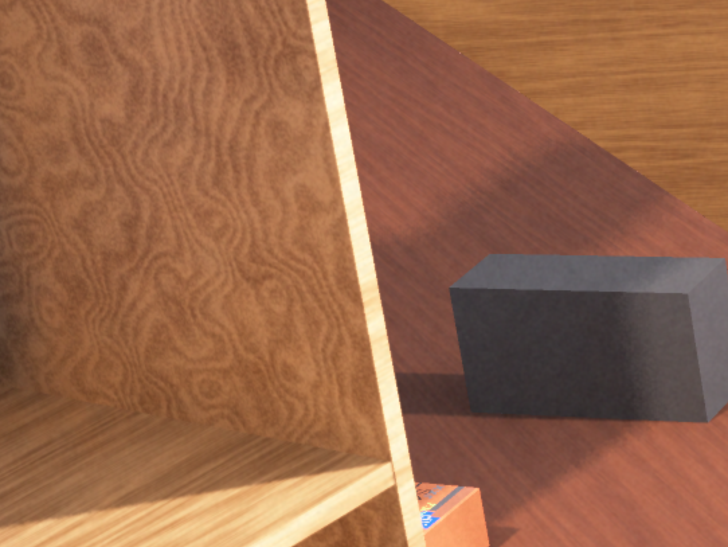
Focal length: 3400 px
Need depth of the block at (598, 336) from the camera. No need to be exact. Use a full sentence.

The distance between the lens and the block at (598, 336) is 1.51 metres.

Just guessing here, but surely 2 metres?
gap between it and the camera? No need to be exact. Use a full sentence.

Along the camera's viewing axis, the block at (598, 336) is 1.51 metres out.

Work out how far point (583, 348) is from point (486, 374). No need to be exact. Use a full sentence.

The vector from point (583, 348) to point (486, 374) has a length of 0.05 metres.

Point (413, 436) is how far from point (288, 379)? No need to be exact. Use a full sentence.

As the crow flies, point (288, 379) to point (413, 436) is 0.64 metres.

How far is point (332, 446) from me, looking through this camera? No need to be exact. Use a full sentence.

Point (332, 446) has a depth from the camera of 0.9 metres.

